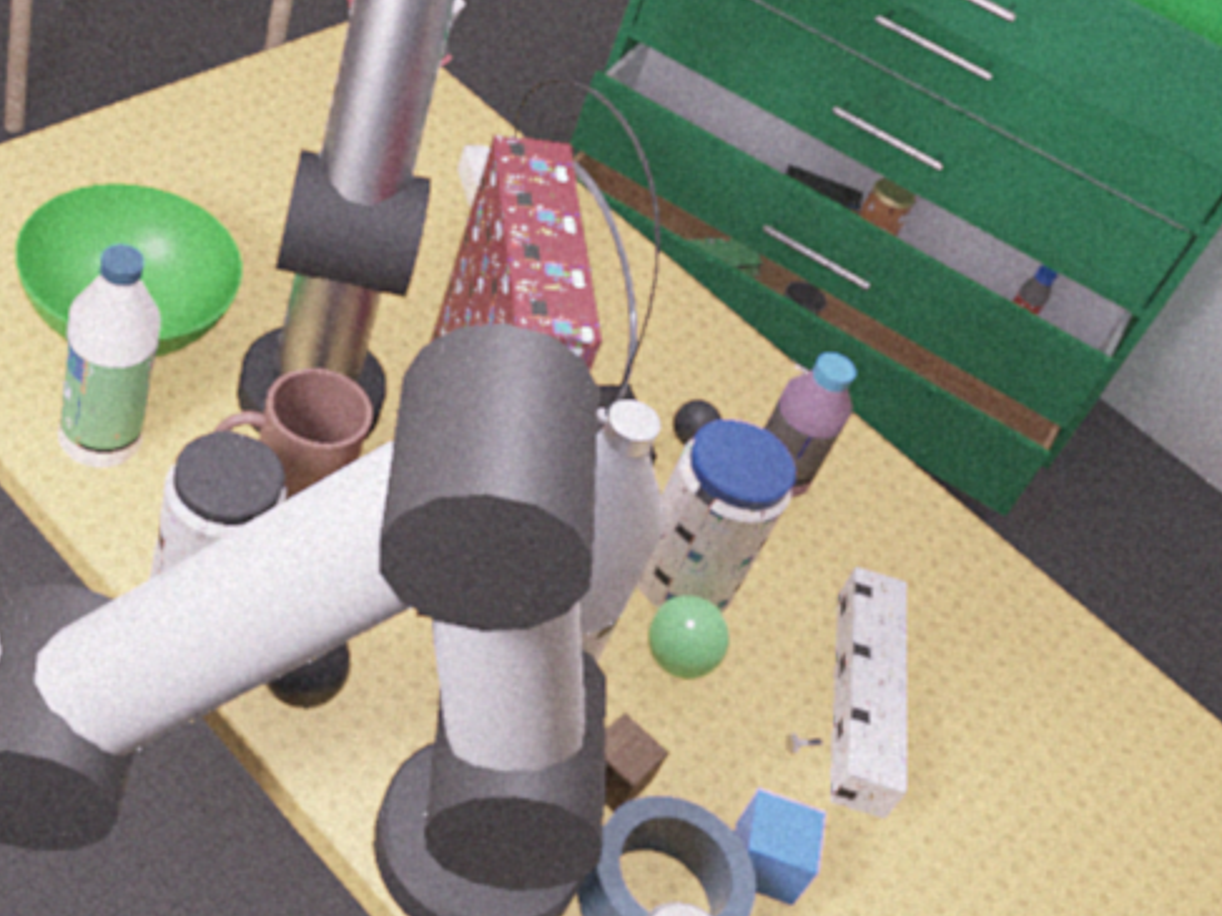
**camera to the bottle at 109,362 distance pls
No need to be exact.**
1.2 m from the camera.

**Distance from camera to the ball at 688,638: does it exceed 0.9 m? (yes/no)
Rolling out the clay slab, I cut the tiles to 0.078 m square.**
Yes

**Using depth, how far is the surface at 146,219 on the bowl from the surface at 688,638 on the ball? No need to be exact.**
It's about 0.6 m.

